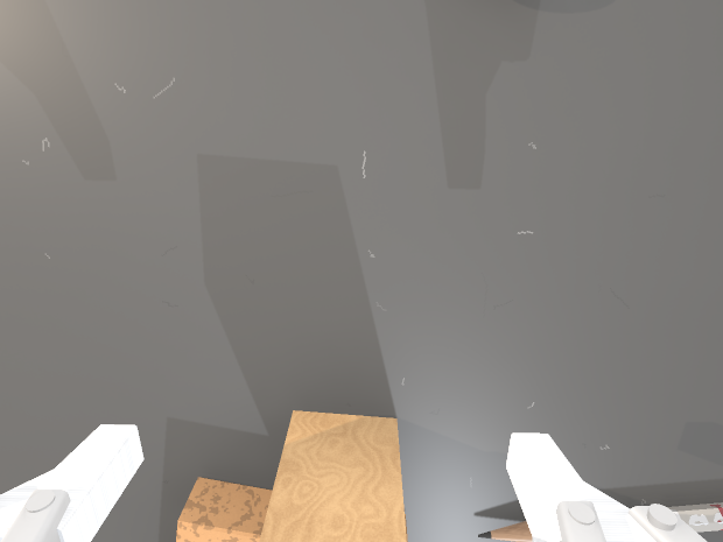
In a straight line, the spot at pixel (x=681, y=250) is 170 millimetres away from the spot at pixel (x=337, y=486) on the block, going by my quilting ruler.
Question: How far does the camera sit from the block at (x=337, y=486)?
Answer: approximately 171 millimetres

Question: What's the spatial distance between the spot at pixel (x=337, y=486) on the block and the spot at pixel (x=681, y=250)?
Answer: 170 millimetres

